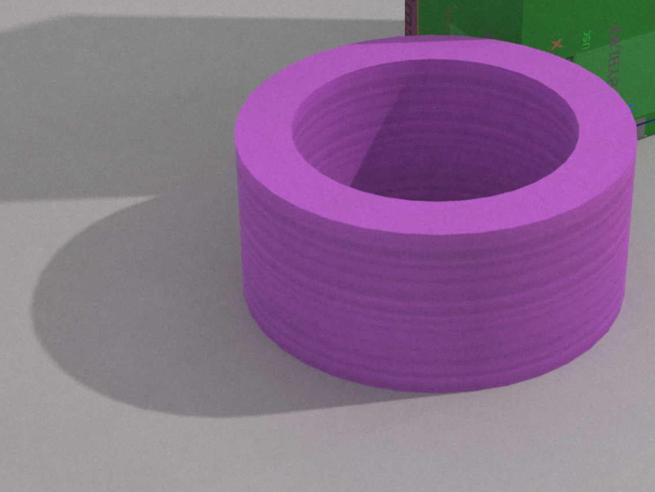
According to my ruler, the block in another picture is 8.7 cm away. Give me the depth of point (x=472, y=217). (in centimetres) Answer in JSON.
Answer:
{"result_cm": 44.1}
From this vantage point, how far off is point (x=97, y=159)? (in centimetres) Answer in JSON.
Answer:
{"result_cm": 56.3}
